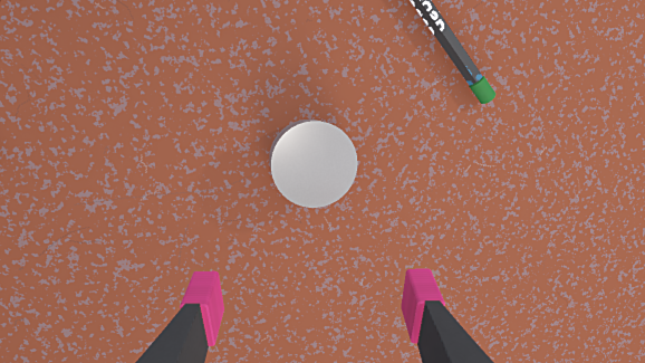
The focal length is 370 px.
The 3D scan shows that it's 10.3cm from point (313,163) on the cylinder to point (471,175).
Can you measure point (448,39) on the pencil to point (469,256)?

About 13.1cm.

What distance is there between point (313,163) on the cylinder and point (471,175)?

10.3cm.

